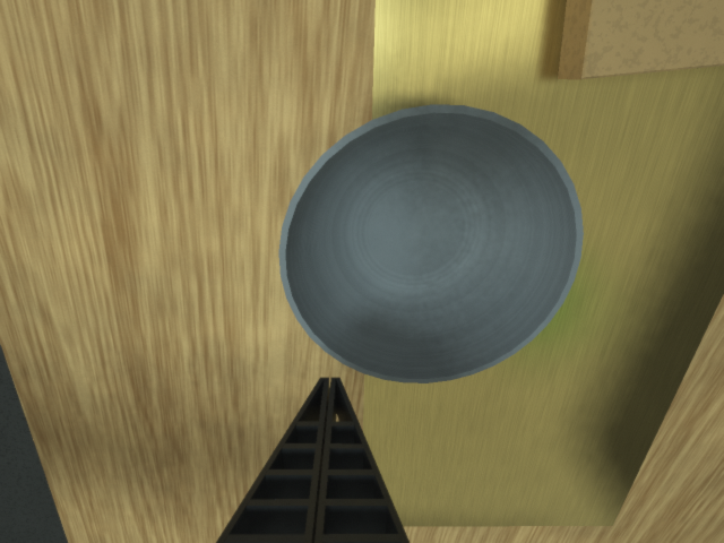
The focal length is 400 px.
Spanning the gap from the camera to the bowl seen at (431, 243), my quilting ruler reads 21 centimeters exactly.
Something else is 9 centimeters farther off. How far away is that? 30 centimeters
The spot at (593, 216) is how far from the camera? 20.9 centimeters
